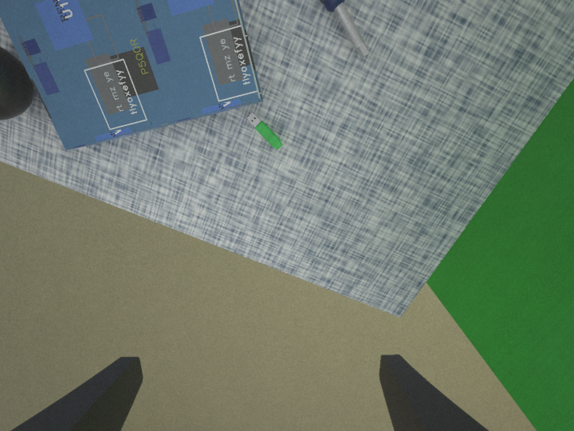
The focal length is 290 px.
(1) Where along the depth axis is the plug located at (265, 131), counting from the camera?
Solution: The camera depth at the plug located at (265, 131) is 0.281 meters.
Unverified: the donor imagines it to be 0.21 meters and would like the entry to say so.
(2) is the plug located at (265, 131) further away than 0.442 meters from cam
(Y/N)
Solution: N
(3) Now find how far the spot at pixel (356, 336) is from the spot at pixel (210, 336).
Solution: Taking depth into account, the spot at pixel (210, 336) and the spot at pixel (356, 336) are 0.717 meters apart.
